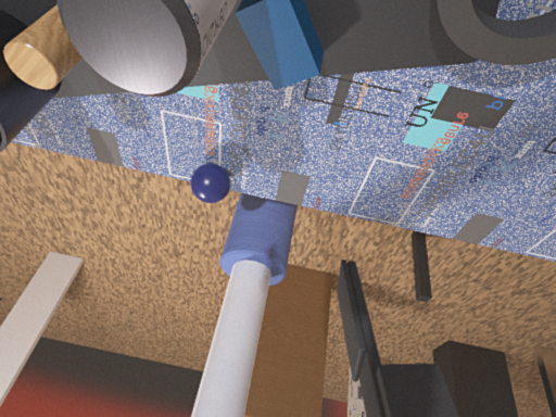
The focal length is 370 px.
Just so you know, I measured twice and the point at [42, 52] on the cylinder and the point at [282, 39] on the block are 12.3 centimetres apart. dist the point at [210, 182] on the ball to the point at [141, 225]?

About 149.5 centimetres.

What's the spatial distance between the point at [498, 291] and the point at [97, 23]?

About 185.8 centimetres.

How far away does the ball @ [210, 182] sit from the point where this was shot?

About 29 centimetres.

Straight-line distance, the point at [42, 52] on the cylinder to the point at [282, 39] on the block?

12.3 centimetres.

